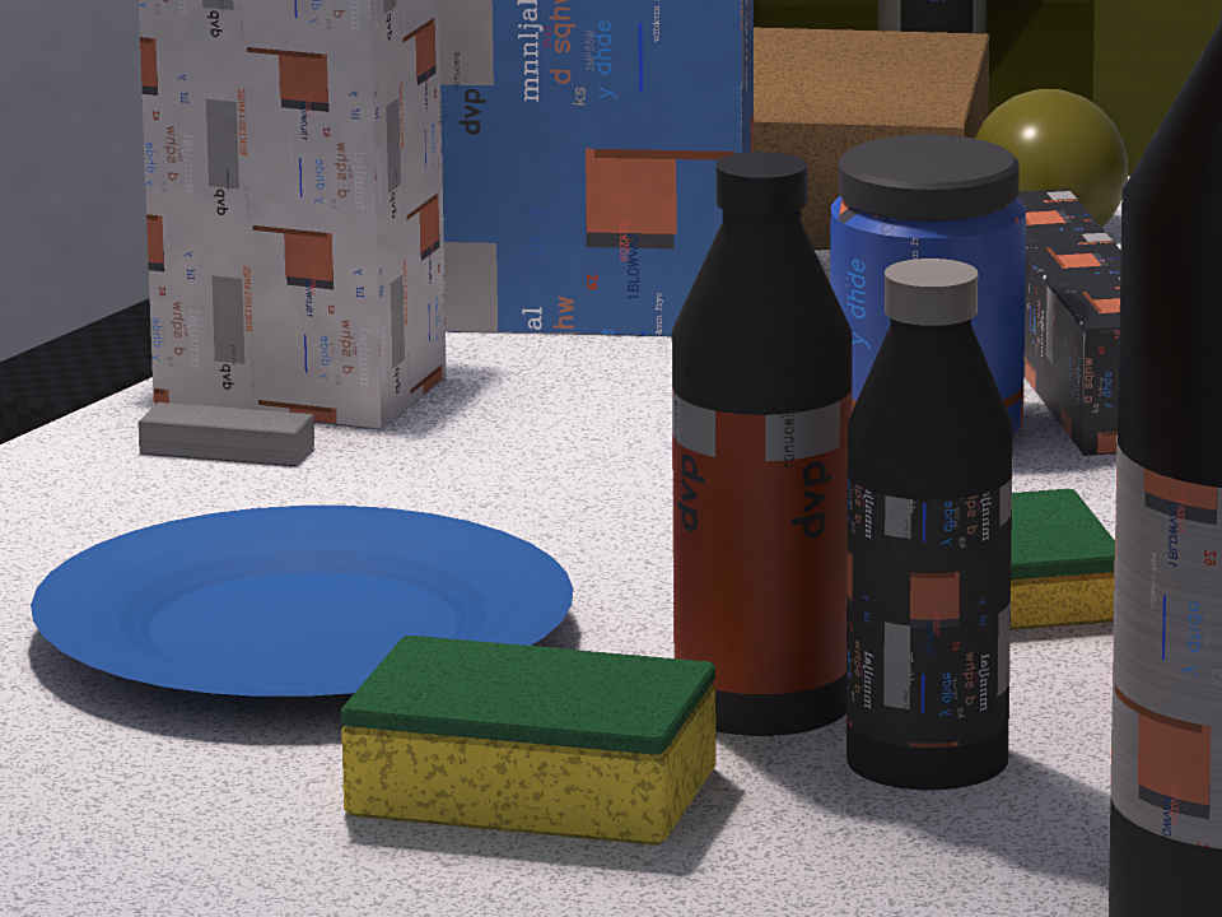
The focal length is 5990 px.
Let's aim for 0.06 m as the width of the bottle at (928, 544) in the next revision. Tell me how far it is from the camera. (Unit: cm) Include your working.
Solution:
Actual size ≈ 5.3 cm
Opposite edges: (846, 523), (1011, 524)
Size in the image = √((1011 − 846)² + (524 − 523)²) = 165 px
Distance from the camera = focal length × actual size / size in the image = 5990 × 5.3 / 165 = 192.4 cm
